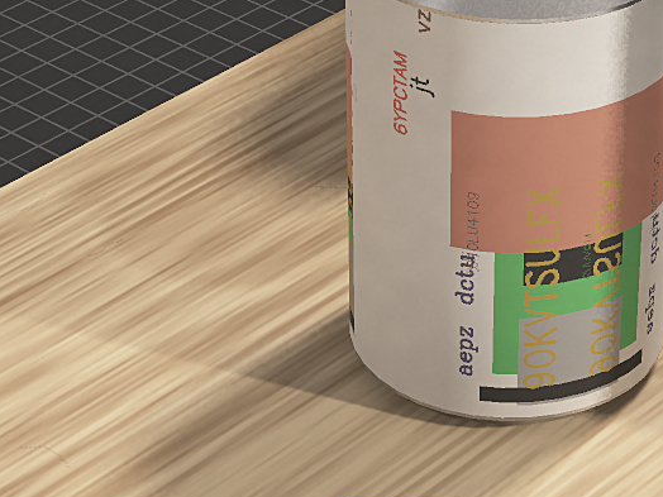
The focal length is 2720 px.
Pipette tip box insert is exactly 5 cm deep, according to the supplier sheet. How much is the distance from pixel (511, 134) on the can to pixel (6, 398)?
roughly 14 cm
